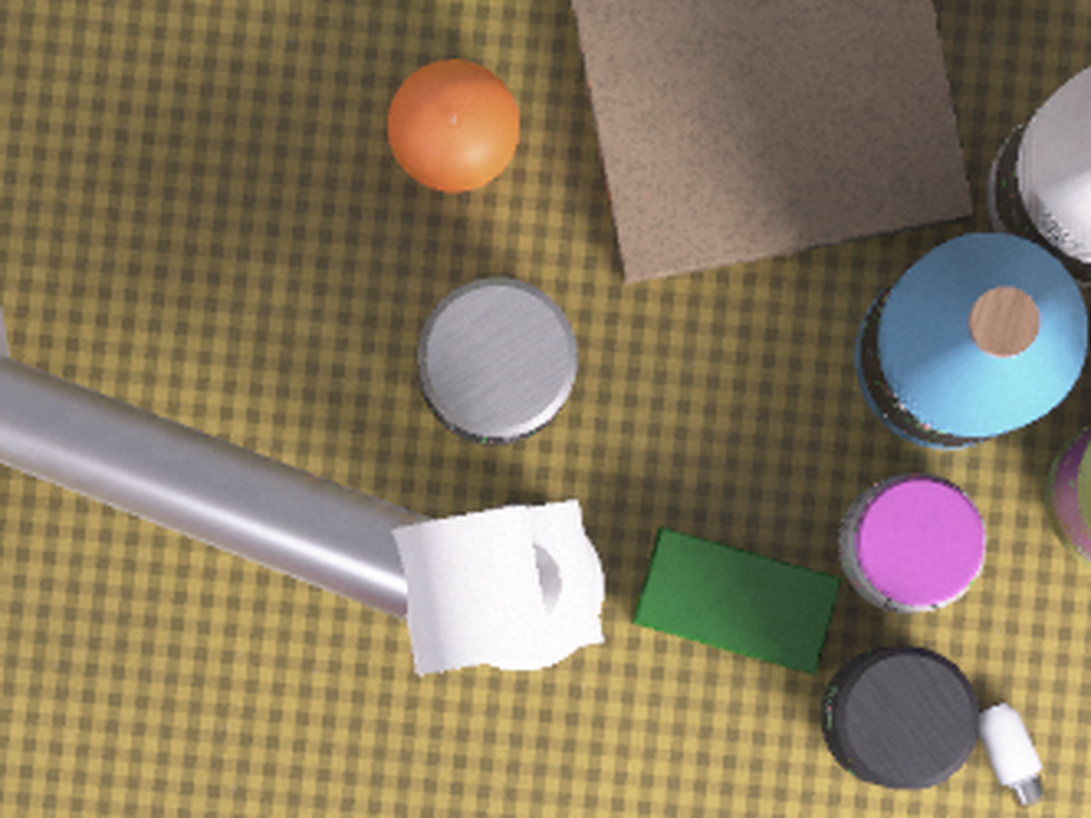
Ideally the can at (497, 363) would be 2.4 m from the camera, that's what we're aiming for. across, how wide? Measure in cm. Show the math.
Distance from the camera ≈ 294.4 cm
Endpoints: (424, 325), (565, 396)
Apparent size = √((565 - 424)² + (396 - 325)²) = 158 px
Focal length ≈ 6380 px
Physical size = distance from the camera · apparent size / focal length = 294.4 · 158 / 6380 = 7.3 cm
